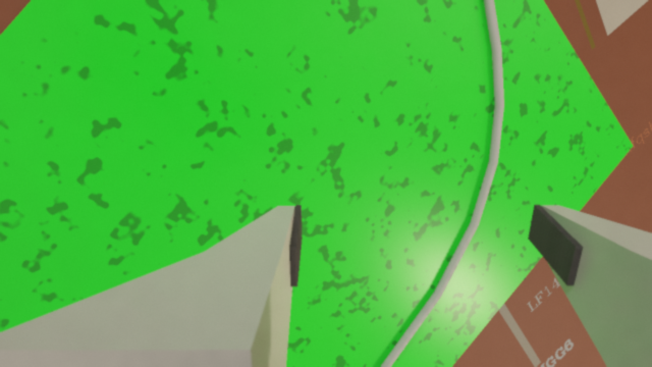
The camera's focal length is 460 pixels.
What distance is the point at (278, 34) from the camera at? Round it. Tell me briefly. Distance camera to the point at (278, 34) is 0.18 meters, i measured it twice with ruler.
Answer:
0.18 meters, going by the figure you gave.
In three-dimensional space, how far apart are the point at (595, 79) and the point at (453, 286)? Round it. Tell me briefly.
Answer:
0.13 meters
